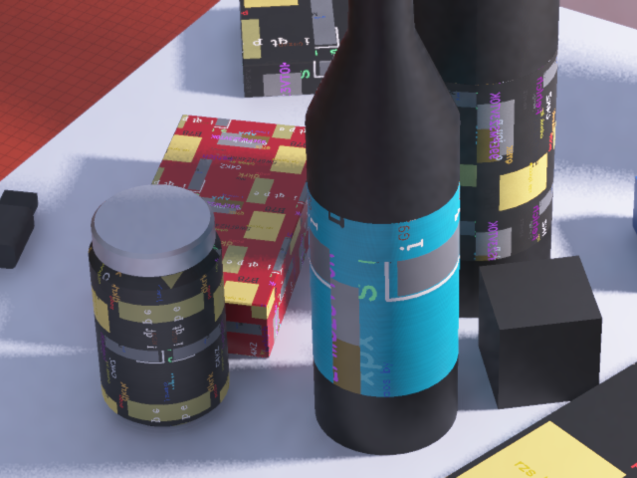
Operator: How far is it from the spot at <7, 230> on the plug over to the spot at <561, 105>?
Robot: 0.36 meters or so.
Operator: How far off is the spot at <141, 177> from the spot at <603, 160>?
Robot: It's about 0.28 meters.
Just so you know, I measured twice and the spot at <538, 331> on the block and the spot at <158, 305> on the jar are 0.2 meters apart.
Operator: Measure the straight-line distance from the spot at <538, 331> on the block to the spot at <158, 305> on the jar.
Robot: According to the information above, 0.2 meters.
